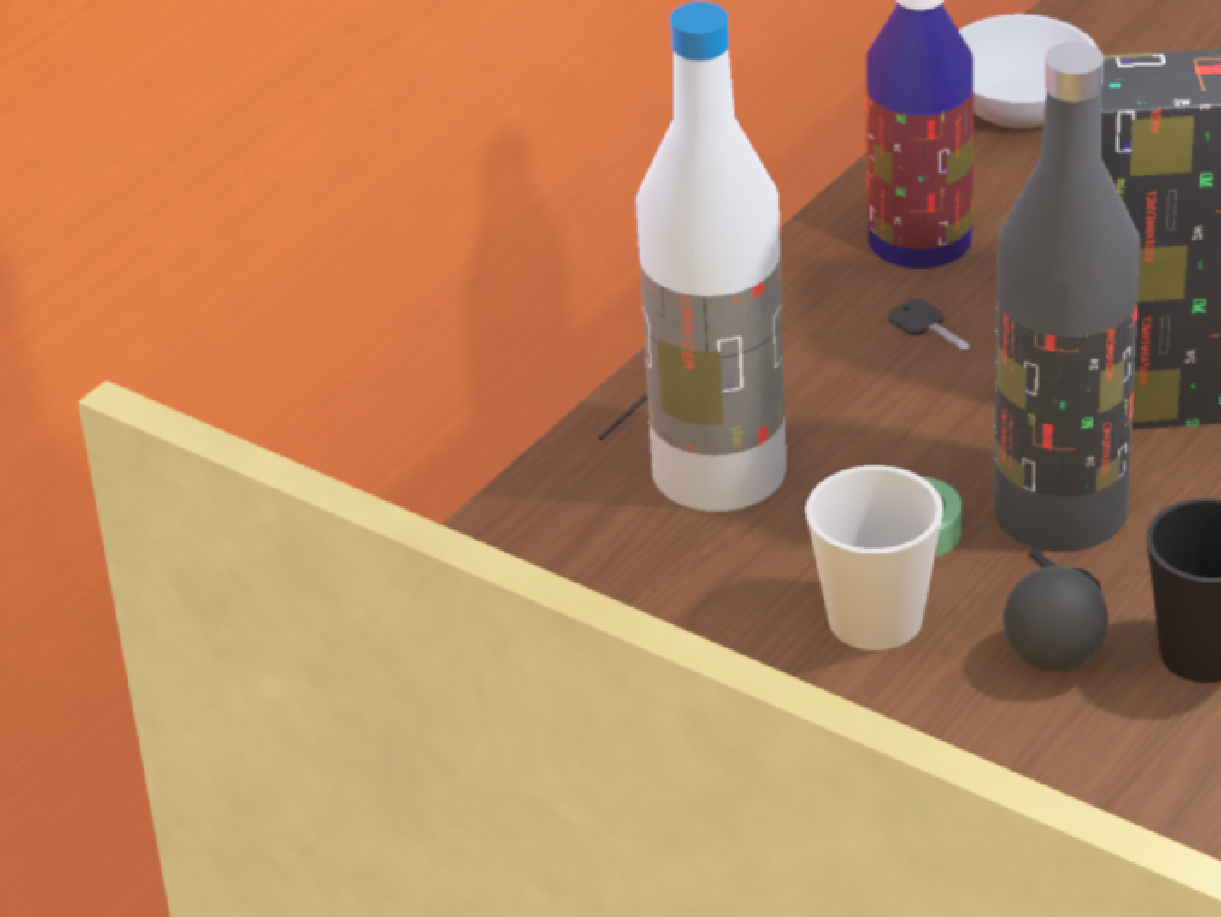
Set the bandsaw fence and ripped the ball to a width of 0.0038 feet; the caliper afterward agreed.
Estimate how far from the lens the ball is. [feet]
about 6.8 feet
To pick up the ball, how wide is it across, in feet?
I think there's been a mix-up: it looks like 0.2 feet, not 0.0038 feet.
